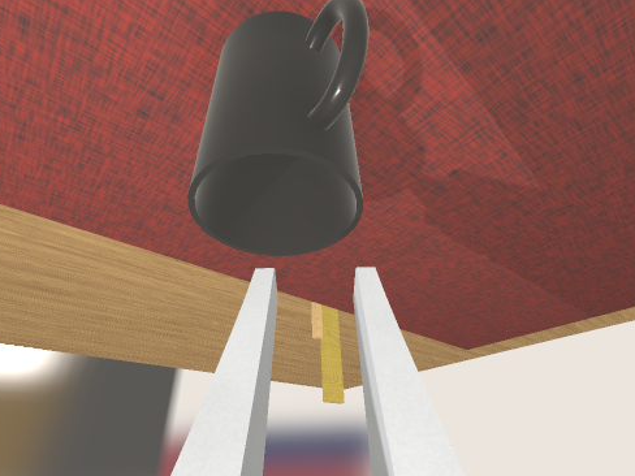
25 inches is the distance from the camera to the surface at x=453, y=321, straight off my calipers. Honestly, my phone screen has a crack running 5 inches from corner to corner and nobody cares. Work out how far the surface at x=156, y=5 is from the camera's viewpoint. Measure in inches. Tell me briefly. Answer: 7 inches from the camera.
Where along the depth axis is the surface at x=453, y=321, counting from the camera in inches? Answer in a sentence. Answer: The answer is 25 inches.
